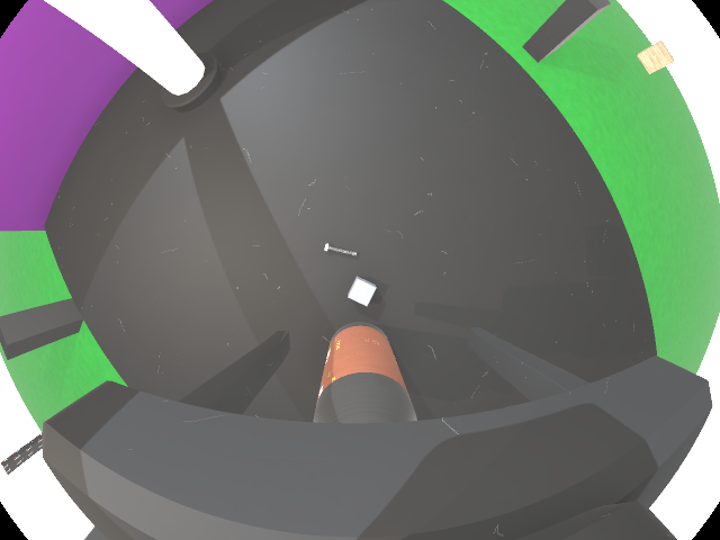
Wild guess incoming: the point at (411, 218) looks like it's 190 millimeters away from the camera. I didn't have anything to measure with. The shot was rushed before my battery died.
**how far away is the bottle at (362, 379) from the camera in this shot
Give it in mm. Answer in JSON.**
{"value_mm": 155}

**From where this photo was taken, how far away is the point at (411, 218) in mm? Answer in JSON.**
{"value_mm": 274}

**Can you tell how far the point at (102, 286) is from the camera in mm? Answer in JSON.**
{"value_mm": 268}

